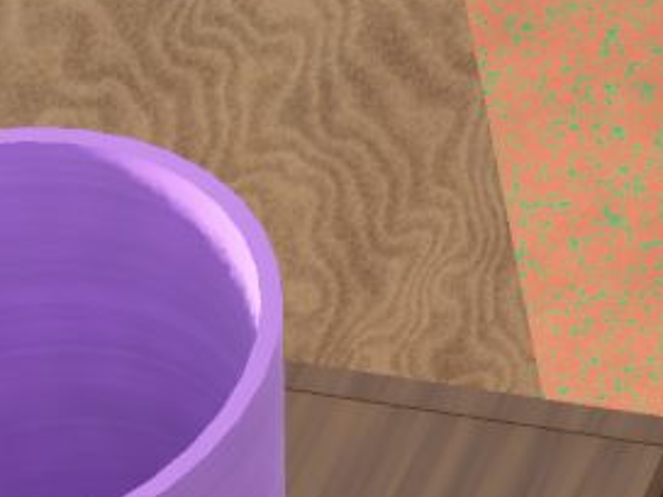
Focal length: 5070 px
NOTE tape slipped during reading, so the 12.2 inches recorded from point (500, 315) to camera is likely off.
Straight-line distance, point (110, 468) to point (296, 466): 1.5 inches.
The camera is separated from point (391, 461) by 30.1 inches.
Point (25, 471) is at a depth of 29.2 inches.
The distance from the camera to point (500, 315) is 58.8 inches.
